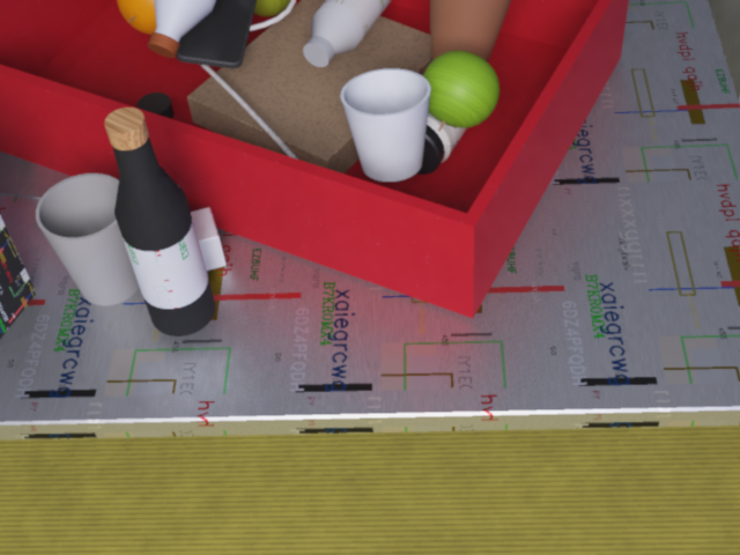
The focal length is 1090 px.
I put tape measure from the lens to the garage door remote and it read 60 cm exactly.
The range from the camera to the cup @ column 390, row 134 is 97.1 cm.
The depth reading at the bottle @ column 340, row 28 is 112.4 cm.
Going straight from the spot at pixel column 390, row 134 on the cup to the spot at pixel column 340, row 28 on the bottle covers 20.6 cm.
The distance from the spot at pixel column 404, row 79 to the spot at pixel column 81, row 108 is 30.5 cm.
